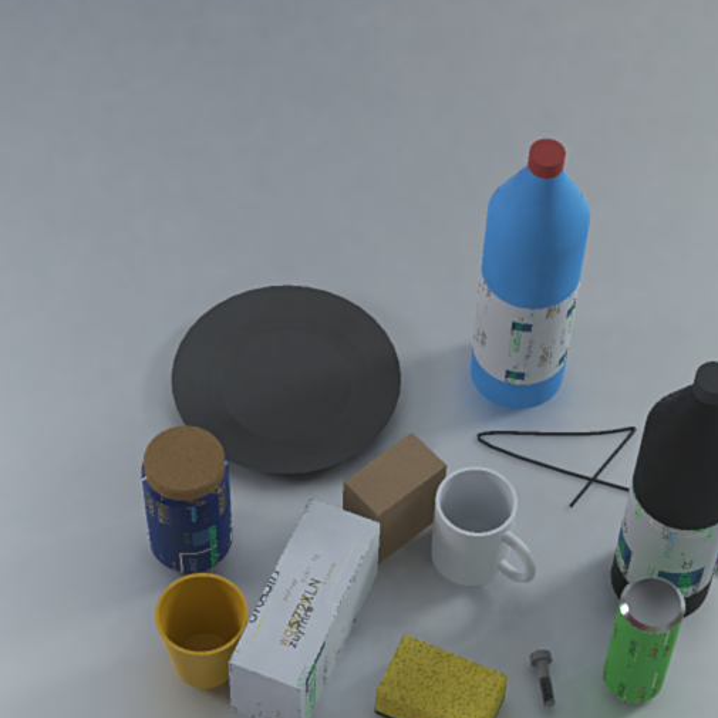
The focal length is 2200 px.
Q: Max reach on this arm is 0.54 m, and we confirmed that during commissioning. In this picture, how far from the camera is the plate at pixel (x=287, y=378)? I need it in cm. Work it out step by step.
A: Real size ≈ 21.1 cm
Opposite edges: (172, 379), (400, 379)
Size in the image = 400 - 172 = 228 px
Distance from the camera = focal length * real size / size in the image = 2200 * 21.1 / 228 = 203.6 cm
